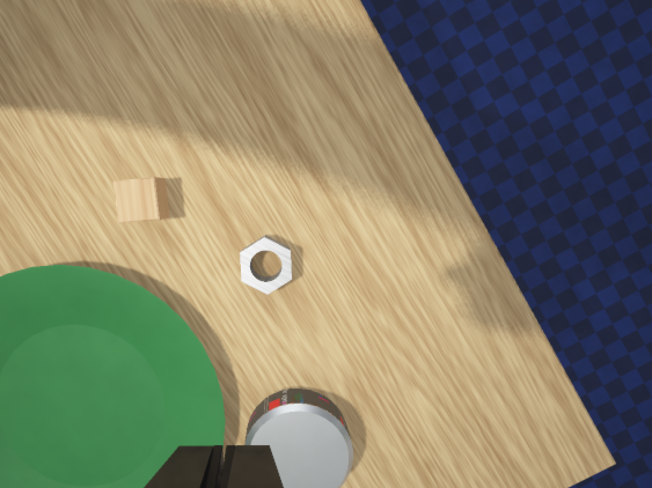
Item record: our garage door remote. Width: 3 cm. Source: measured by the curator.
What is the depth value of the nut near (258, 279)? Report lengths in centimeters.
33.4
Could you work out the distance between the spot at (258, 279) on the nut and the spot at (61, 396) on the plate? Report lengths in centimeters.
19.8
